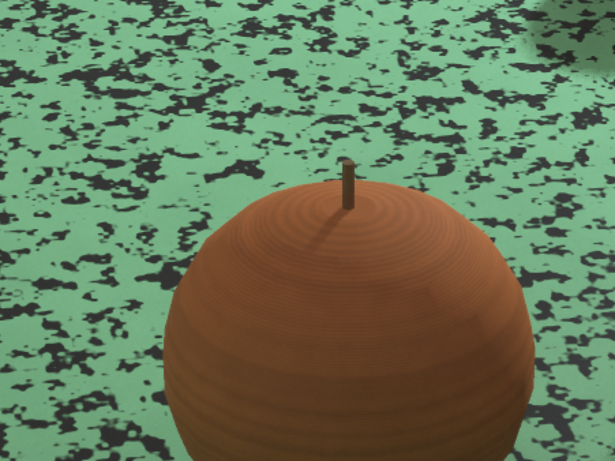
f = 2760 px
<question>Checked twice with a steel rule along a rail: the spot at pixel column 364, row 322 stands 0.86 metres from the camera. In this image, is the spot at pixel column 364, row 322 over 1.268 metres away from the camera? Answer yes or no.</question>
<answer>No.</answer>
